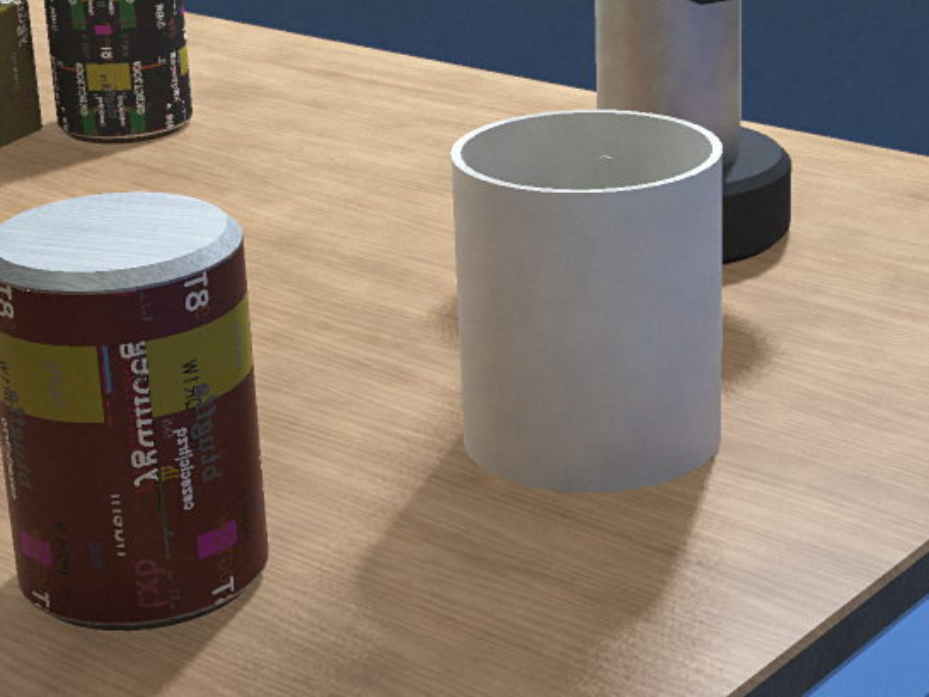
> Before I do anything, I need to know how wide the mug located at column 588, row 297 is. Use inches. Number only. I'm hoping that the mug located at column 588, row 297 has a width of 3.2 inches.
3.3
